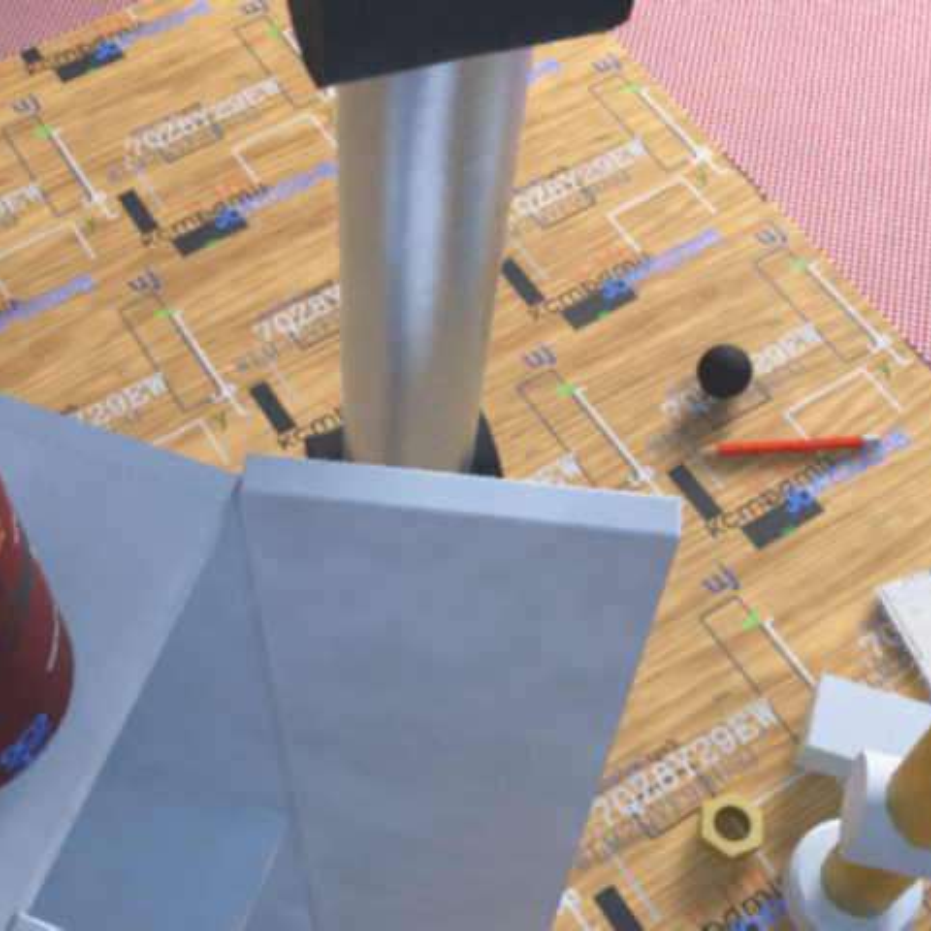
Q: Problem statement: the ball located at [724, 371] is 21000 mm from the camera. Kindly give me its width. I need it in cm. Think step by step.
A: 21000 mm can't be right, so I'll go by the picture.
Depth ~ 116.5 cm
Edges: (697, 371), (751, 371)
Size in pixels = 751 - 697 = 54 px
Focal length ~ 1530 px
Physical size = depth * size in pixels / focal length = 116.5 * 54 / 1530 = 4.1 cm
